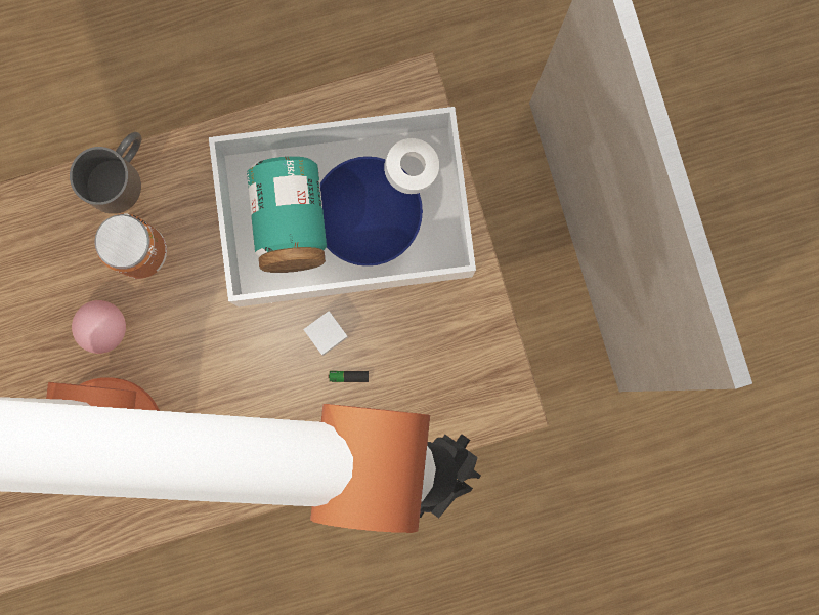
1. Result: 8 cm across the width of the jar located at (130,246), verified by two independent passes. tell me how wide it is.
I'll go with the given 8 cm.
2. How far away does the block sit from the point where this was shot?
The depth is 254 cm.
